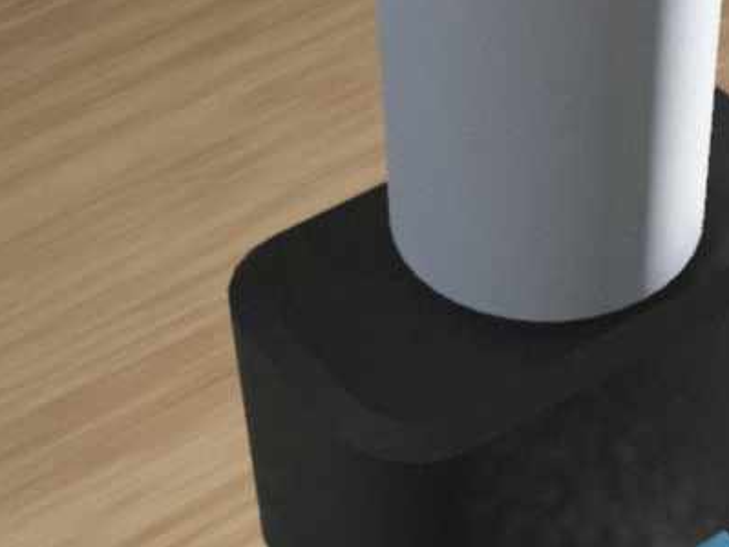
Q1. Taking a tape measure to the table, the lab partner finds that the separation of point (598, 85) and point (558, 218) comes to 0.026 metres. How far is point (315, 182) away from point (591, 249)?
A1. Straight line: 0.669 metres.

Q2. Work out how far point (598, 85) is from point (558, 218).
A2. Based on your figure, 0.026 metres.

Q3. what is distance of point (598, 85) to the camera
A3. That's 0.288 metres.

